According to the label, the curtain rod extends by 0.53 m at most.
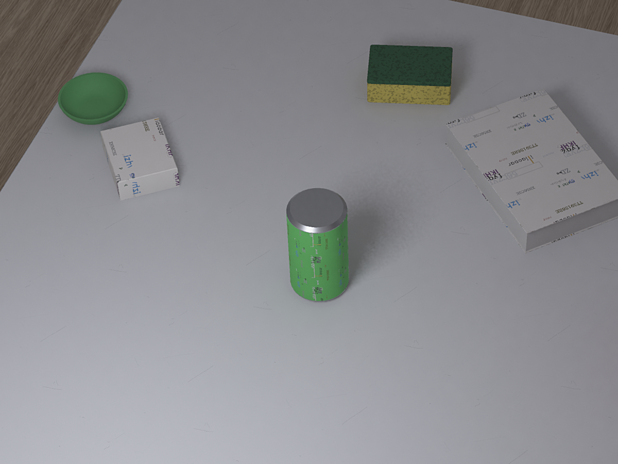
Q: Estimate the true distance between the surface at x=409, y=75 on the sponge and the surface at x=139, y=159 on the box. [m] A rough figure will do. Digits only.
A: 0.3
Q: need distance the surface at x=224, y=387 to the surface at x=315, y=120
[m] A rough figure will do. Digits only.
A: 0.4
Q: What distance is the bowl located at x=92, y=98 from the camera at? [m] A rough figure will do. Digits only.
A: 2.3
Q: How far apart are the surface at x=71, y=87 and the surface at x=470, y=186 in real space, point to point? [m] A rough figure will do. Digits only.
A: 0.5
